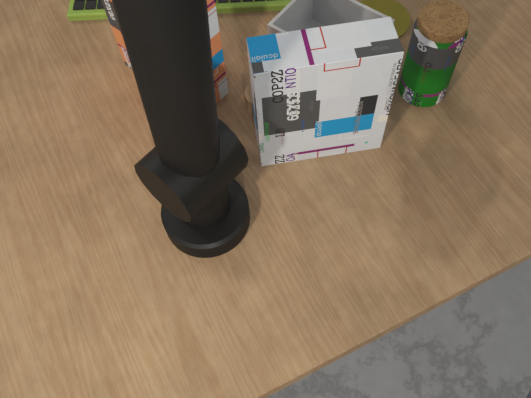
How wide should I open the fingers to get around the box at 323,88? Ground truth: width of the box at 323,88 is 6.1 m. About 0.164 m, going by the photo. Is 6.1 m a typo?
